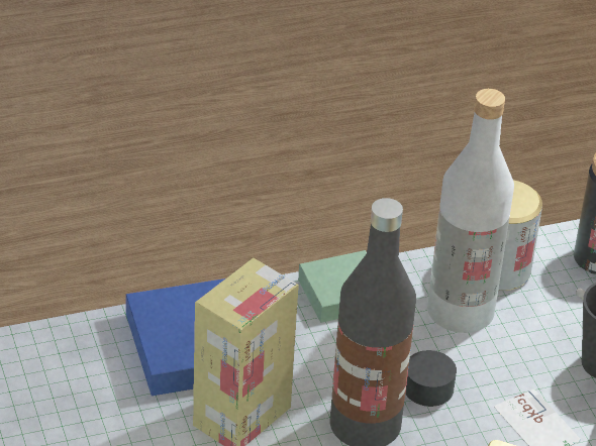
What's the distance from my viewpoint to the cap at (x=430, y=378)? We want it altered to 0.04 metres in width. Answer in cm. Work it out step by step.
True size ≈ 5.0 cm
Opposite edges: (407, 375), (454, 381)
Size in pixels = √((454 − 407)² + (381 − 375)²) = 47 px
Focal length ≈ 2030 px
Depth = focal length × true size ÷ size in pixels = 2030 × 5.0 ÷ 47 = 216.0 cm
